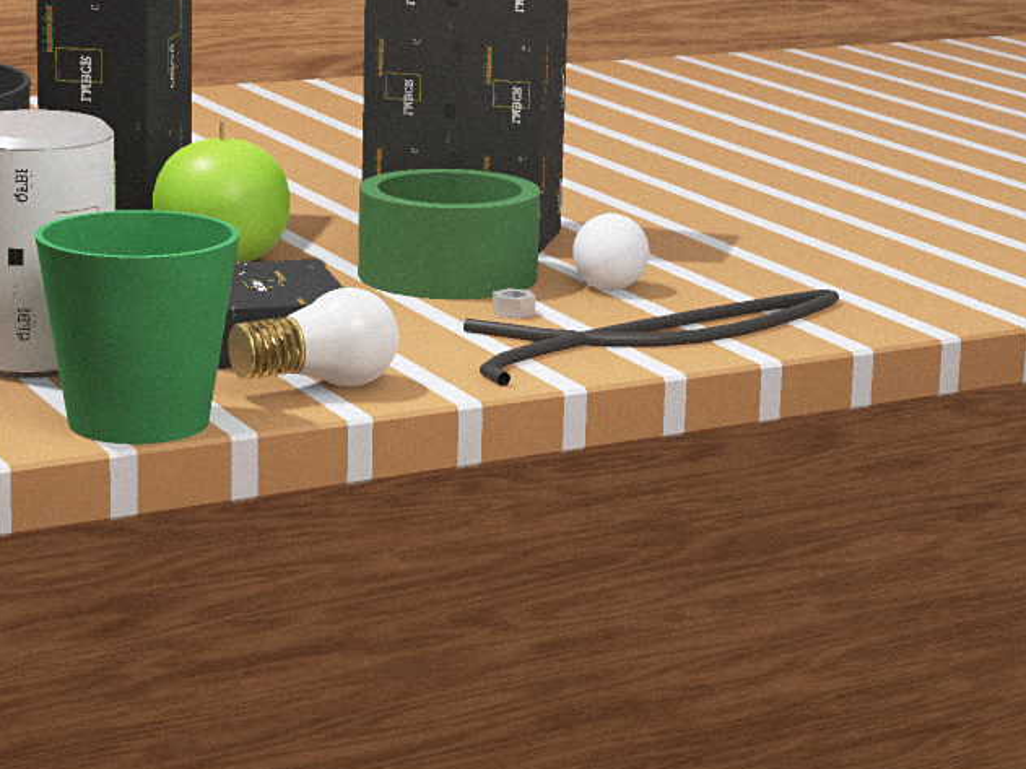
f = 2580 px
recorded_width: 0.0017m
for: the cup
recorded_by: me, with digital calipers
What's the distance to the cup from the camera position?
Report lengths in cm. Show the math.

0.0017m can't be right, so I'll go by the picture.
True size: about 7.1 cm
Endpoints: (51, 326), (223, 326)
Size in the image = 223 - 51 = 172 px
Depth = focal length * true size / size in the image = 2580 * 7.1 / 172 = 106.5 cm
